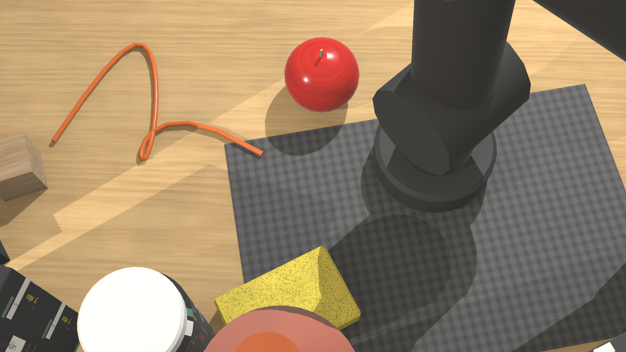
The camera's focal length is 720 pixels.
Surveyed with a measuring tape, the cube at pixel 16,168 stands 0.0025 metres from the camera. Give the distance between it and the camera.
I think there's been a mix-up: it looks like 0.63 metres, not 0.0025 metres.

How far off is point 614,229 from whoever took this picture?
0.639 metres

